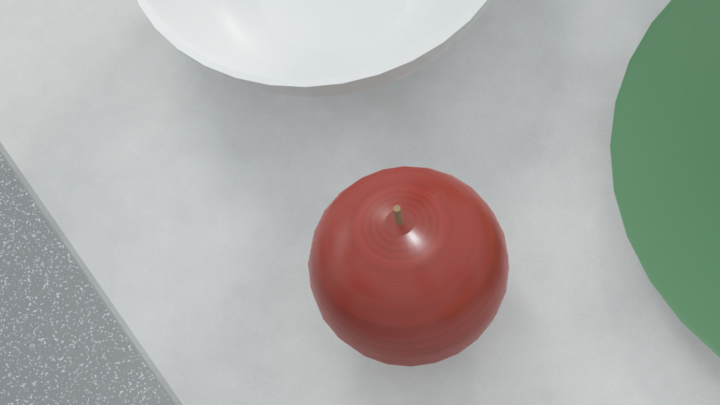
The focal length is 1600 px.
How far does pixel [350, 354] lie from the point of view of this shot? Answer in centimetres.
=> It's about 60.2cm away.
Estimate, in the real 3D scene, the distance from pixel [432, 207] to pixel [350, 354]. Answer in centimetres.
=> Around 7.9cm.
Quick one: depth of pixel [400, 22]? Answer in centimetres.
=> Depth: 66.8cm.
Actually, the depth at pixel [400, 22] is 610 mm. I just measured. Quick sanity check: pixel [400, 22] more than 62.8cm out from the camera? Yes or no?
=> No.
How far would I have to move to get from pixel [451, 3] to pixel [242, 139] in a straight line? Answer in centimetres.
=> It comes to 9.4cm.
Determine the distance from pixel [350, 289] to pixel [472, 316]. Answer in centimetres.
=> Straight line: 4cm.
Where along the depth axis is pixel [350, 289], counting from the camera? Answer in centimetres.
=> The camera is 50.4cm from pixel [350, 289].
